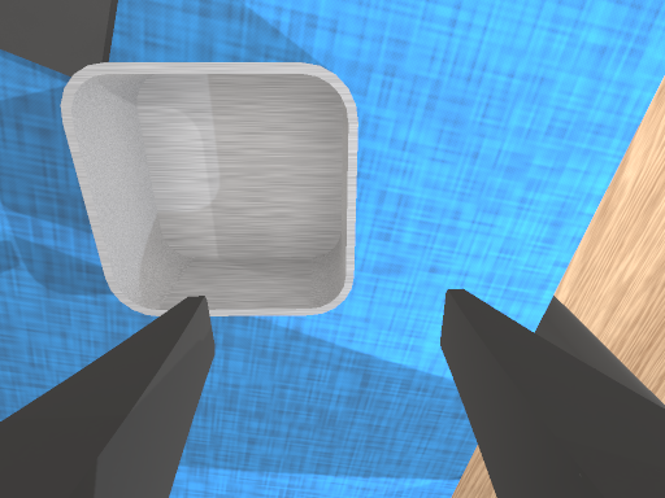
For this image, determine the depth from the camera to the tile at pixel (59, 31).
Roughly 22.7 centimetres from the viewpoint.
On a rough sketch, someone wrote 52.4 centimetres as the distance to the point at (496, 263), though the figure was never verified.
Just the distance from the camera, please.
Estimated at 30.4 centimetres.
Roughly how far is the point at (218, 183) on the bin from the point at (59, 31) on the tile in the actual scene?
~12.2 centimetres
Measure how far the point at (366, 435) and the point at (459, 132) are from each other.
28.9 centimetres
